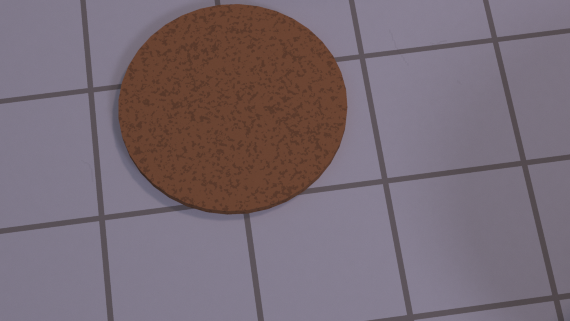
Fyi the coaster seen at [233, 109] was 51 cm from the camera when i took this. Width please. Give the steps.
Distance = 51.0 cm, as given
Edge pixels: (121, 131), (345, 86)
Size in pixels = √((345 − 121)² + (131 − 86)²) = 228 px
Focal length ≈ 1210 px
Actual size = distance × size in pixels ÷ focal length = 51.0 × 228 ÷ 1210 = 9.6 cm
